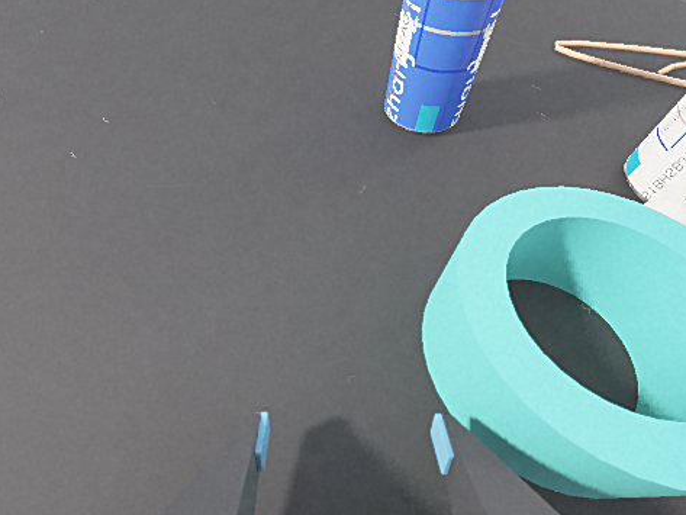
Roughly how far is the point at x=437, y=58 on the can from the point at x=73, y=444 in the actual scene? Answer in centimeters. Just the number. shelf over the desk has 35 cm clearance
25.2
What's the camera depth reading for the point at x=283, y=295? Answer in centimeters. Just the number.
17.5
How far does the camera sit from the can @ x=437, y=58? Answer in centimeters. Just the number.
20.9
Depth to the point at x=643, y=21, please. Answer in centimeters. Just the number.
38.2
